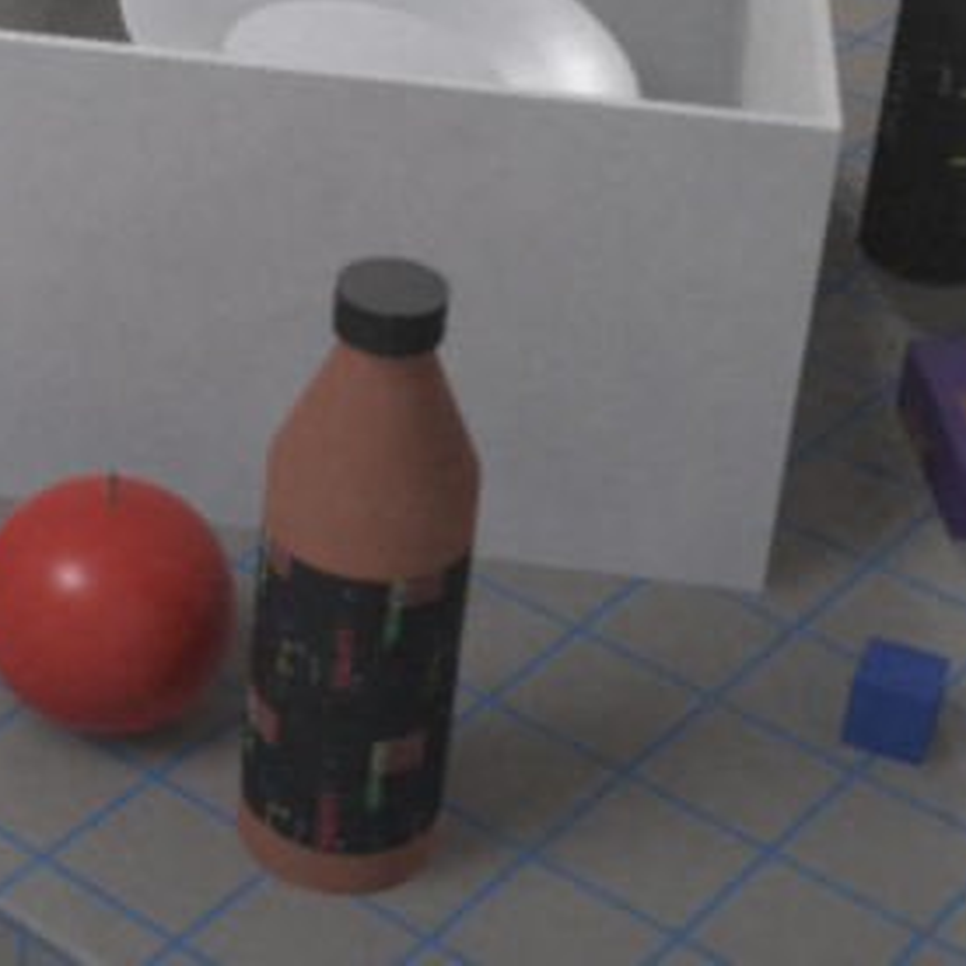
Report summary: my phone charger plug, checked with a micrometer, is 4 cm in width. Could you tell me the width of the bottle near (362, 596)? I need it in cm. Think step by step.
Depth ≈ 86.5 cm
Opposite edges: (261, 566), (466, 585)
Size in pixels = sqrt((466 - 261)^2 + (585 - 566)^2) = 206 px
Focal length ≈ 3200 px
Physical size = depth * size in pixels / focal length = 86.5 * 206 / 3200 = 5.6 cm
